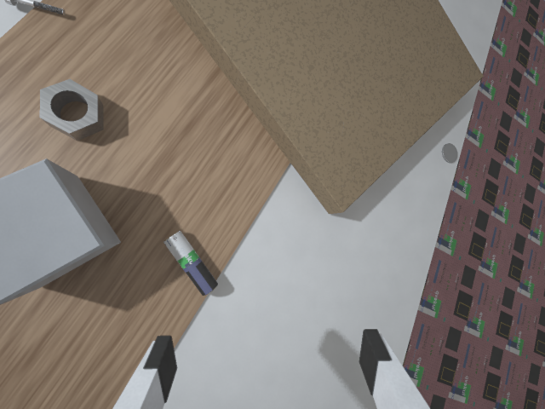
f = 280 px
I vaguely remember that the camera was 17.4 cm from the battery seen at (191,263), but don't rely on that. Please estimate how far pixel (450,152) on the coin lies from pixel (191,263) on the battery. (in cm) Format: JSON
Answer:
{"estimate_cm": 30.2}
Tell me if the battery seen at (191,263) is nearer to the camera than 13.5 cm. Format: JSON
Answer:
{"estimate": false}
